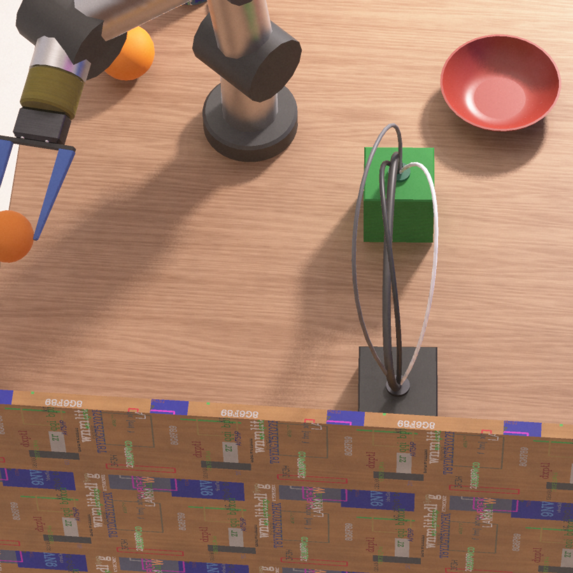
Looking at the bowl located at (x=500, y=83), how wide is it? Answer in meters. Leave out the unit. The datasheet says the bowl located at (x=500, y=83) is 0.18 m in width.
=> 0.18
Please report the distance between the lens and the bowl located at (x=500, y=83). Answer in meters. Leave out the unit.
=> 4.85
